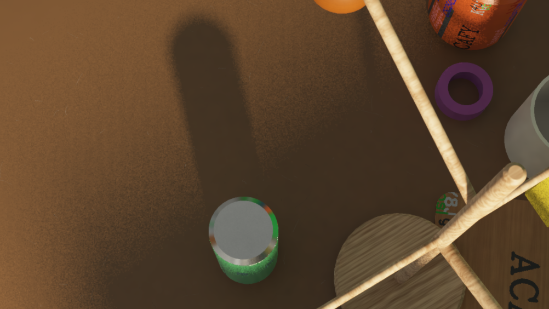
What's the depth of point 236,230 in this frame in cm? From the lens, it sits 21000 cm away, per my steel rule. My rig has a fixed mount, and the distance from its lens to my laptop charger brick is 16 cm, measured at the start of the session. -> 21000 cm can't be right. It looks like about 72.4 cm.
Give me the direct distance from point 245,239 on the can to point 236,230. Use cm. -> roughly 0.9 cm
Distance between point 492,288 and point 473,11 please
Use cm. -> roughly 24.2 cm
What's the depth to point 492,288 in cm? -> roughly 84.5 cm
